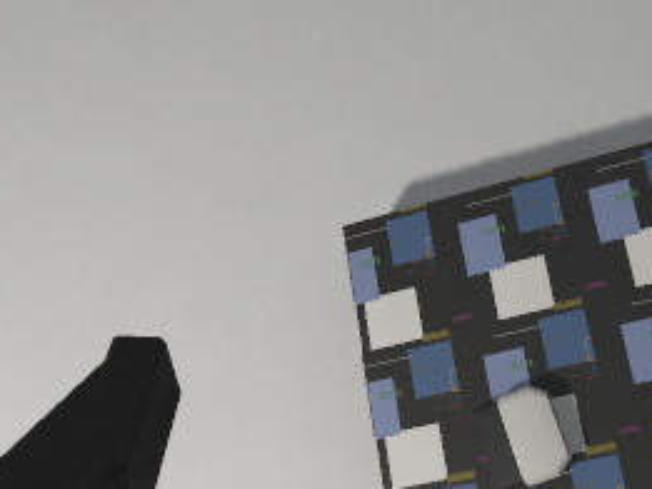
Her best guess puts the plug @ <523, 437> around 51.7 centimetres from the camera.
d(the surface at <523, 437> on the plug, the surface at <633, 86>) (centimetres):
17.1
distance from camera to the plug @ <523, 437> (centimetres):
37
